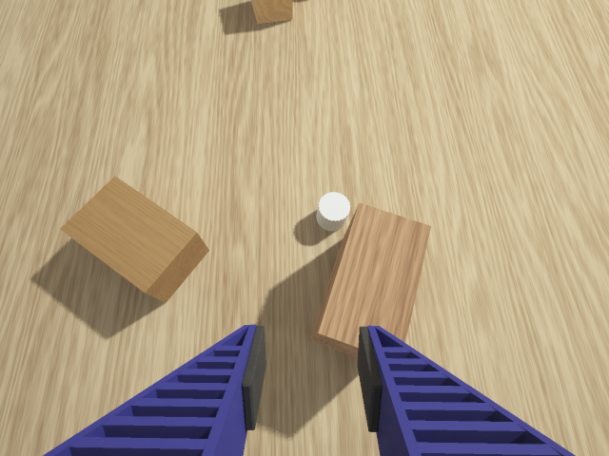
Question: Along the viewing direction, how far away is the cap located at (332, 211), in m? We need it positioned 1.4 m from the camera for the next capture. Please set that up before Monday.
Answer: 0.215 m.

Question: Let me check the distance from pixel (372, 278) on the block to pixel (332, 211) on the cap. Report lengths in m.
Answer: 0.065 m.

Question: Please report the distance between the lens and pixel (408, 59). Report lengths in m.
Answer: 0.29 m.

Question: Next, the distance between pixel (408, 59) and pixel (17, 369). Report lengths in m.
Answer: 0.348 m.

